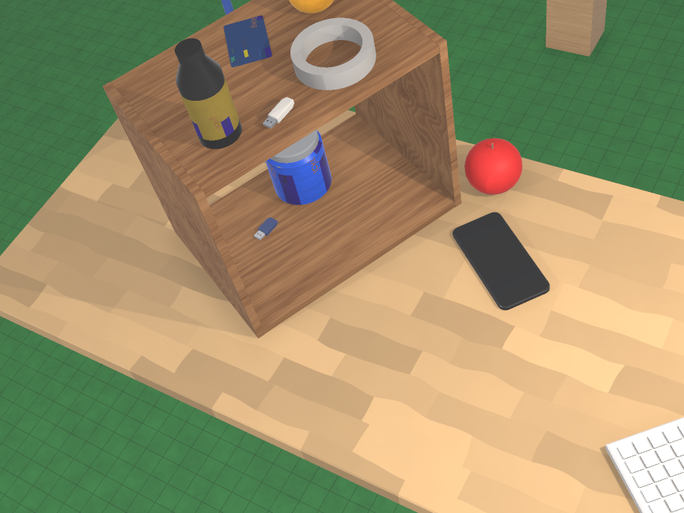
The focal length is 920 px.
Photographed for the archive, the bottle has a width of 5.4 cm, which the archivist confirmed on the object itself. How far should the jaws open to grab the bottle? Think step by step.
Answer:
Actual size ≈ 5.4 cm (your figure)
So the width is 5.4 cm.
